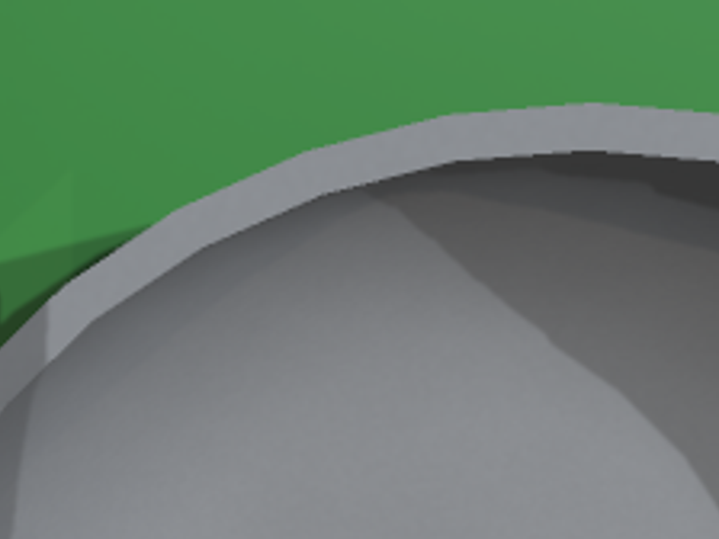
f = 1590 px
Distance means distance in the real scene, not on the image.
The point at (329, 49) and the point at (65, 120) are 2 cm apart.
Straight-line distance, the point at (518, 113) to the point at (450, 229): 2 cm.
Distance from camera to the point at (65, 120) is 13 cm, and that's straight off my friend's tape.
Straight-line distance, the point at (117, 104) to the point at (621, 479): 5 cm.
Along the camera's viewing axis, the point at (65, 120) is 13 cm out.
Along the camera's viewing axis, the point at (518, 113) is 10 cm out.
